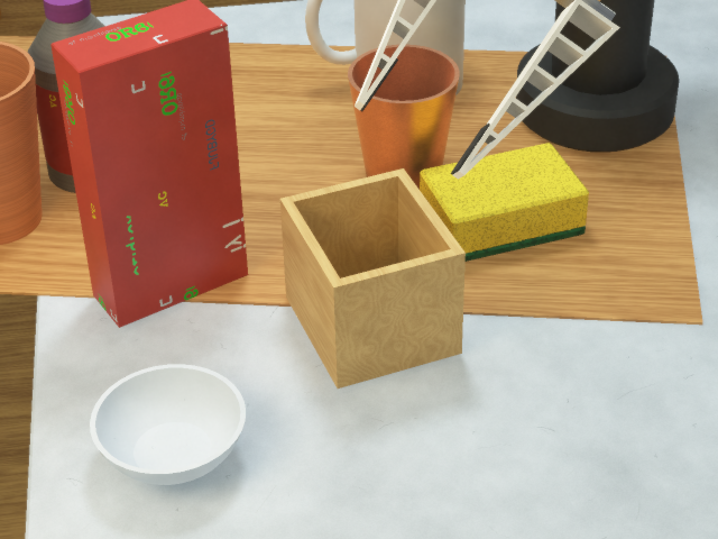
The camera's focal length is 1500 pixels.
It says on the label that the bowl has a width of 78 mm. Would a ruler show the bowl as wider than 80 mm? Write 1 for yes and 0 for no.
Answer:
0
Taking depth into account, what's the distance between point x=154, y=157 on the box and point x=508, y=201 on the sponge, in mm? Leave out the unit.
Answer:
219
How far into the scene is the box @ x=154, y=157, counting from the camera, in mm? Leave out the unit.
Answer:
813
